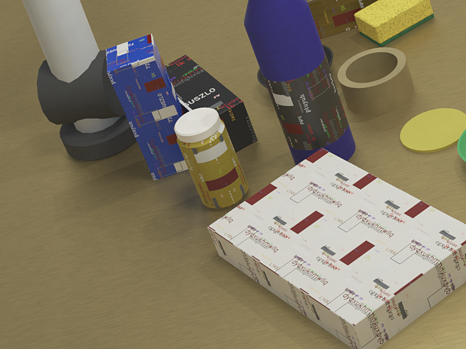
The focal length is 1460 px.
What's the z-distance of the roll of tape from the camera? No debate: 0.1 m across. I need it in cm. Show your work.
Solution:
True span = 10.0 cm (your figure)
Edges: (342, 92), (409, 70)
Span in pixels = √((409 - 342)² + (92 - 70)²) = 71 px
Depth = focal length · true span / span in pixels = 1460 · 10.0 / 71 = 205.6 cm
